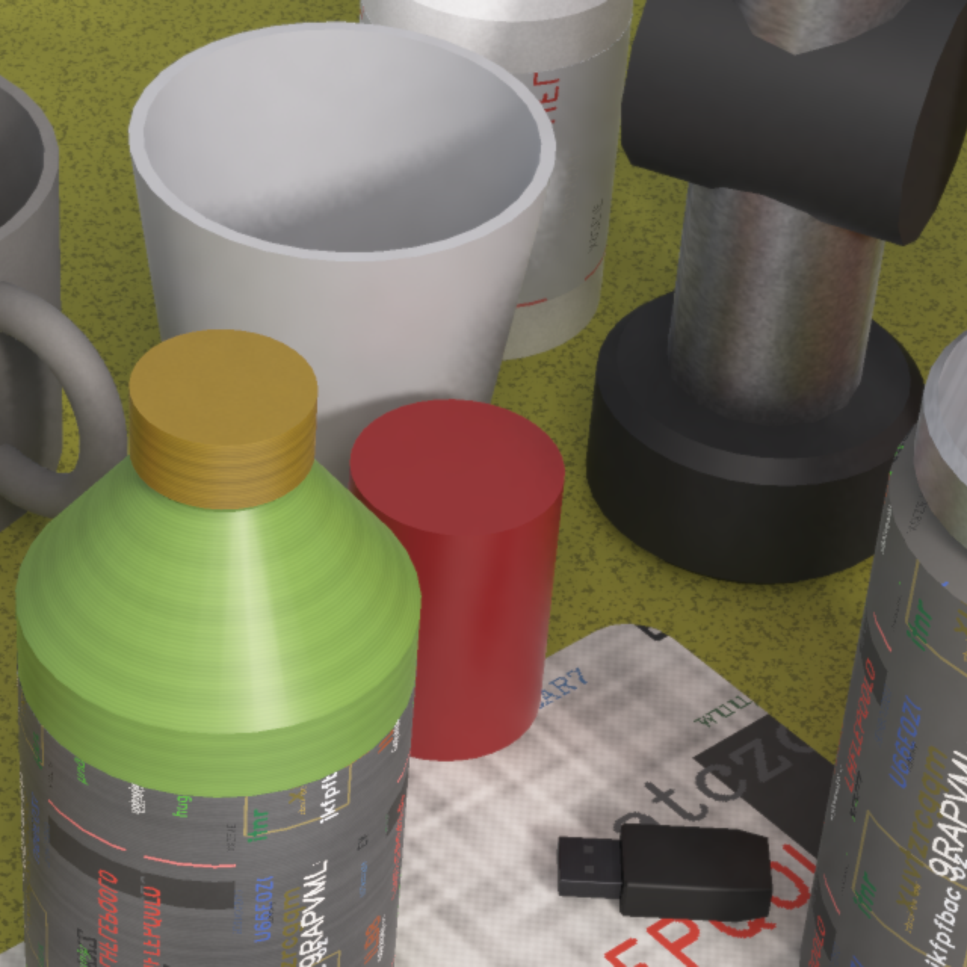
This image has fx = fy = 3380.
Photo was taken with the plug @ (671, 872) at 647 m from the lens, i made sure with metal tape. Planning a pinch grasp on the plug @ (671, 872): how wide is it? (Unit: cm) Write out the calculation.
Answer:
647 m can't be right, so I'll go by the picture.
Distance: about 64.7 cm
Edge pixels: (662, 918), (667, 826)
Size in the image = sqrt((667 - 662)^2 + (918 - 826)^2) = 92 px
Actual size = distance * size in the image / focal length = 64.7 * 92 / 3380 = 1.8 cm
